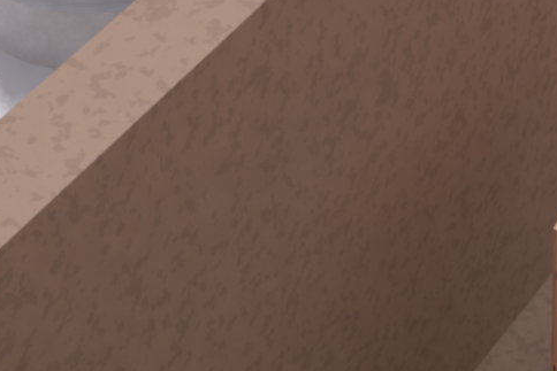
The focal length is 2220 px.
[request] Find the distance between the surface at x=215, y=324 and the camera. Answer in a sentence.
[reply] The depth is 28.9 cm.
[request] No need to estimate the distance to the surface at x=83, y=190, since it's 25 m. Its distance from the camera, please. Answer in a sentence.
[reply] Roughly 24.7 cm. The 25 m figure must have the wrong number or unit.
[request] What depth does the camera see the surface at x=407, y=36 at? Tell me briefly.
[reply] 31.2 cm.
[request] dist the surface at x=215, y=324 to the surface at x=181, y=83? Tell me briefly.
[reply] Just about 4.3 cm.
